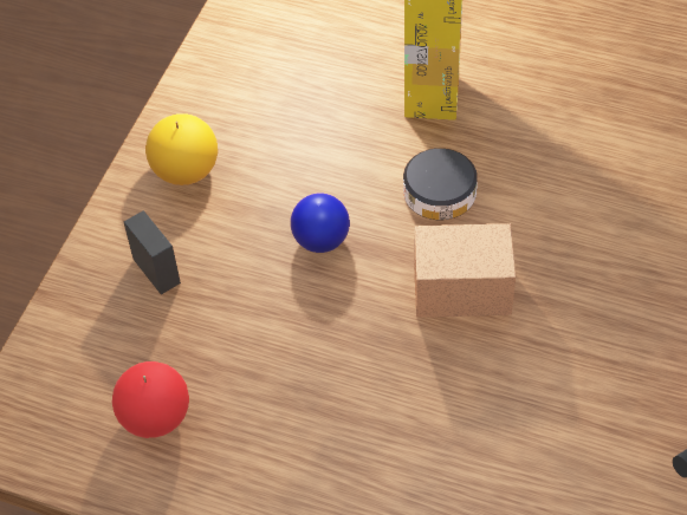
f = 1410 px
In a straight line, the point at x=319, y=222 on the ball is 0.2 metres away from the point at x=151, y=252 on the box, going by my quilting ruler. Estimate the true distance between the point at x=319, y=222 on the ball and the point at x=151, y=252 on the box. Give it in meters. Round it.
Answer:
0.2 metres.
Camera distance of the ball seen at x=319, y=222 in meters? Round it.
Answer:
1.7 metres.
